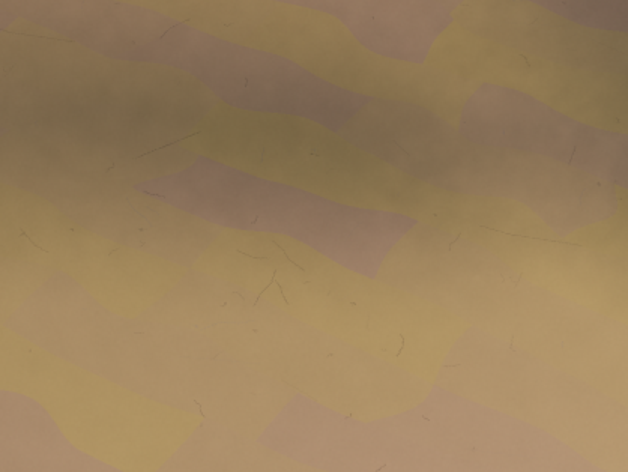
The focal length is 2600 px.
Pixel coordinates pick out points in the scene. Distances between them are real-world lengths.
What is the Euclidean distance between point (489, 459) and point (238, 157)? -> Approximately 217 millimetres
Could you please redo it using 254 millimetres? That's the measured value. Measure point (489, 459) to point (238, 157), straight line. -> 254 millimetres
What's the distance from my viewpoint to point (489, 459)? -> Approximately 1227 millimetres
